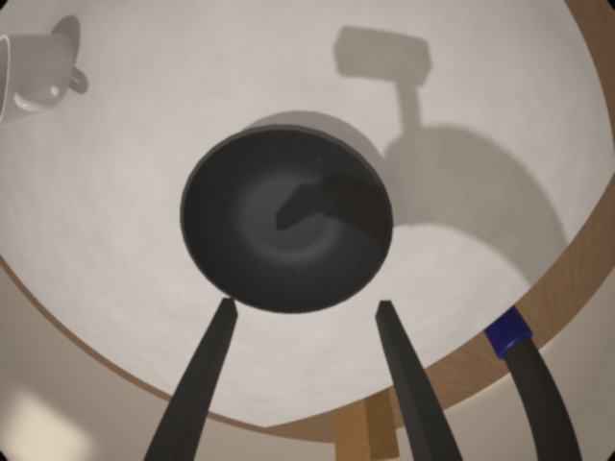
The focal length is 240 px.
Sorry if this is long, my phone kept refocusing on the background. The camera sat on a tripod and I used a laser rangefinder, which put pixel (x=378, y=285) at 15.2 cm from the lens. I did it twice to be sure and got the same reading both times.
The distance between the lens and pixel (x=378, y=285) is 15.2 cm.
